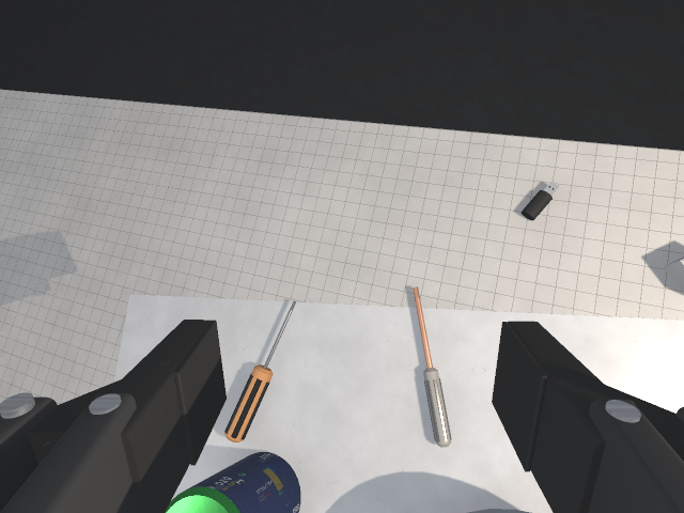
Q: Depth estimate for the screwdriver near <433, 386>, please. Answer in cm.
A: 34.5 centimeters
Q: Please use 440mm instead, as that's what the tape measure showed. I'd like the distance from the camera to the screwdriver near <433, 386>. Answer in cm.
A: 44 centimeters
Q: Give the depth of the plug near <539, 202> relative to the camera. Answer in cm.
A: 45.8 centimeters
